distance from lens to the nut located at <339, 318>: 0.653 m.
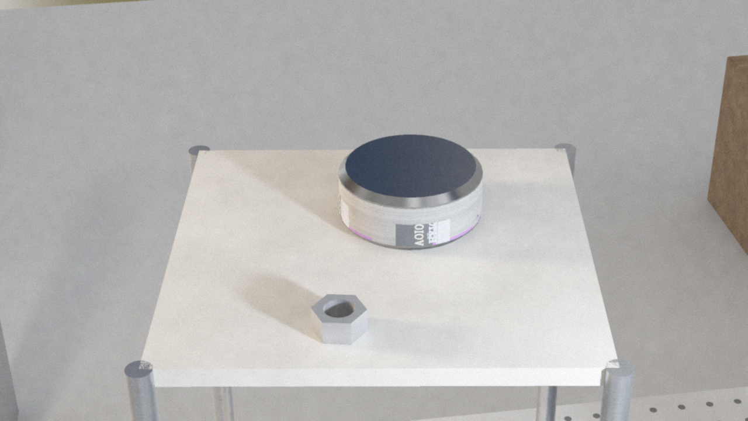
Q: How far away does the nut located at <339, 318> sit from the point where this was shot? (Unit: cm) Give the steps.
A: Distance = 65.3 cm (as stated)
There's nothing to calculate: the depth is 65.3 cm.
